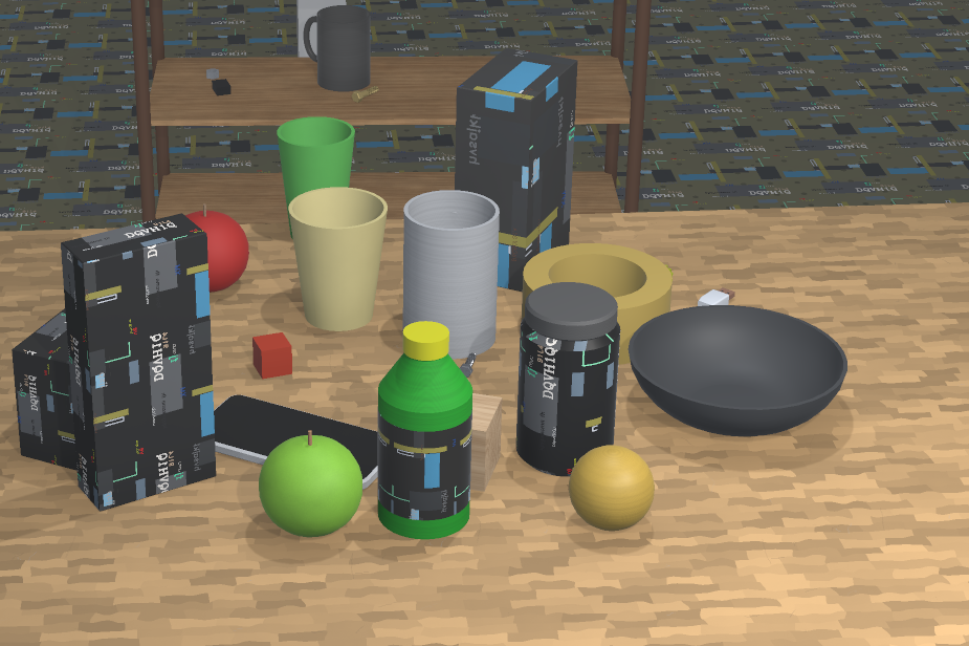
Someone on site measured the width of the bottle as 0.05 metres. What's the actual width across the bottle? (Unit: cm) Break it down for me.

Physical size = 5.0 cm (from the question)
Answer: 5.0 cm
